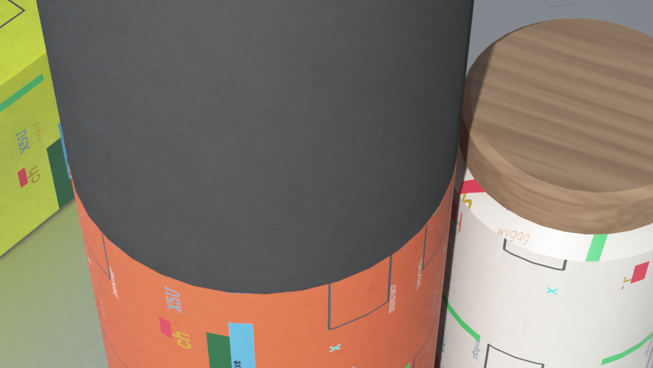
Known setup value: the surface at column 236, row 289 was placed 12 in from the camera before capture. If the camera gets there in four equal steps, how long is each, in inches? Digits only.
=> 3
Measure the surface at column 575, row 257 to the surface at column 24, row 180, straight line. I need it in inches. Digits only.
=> 8.4
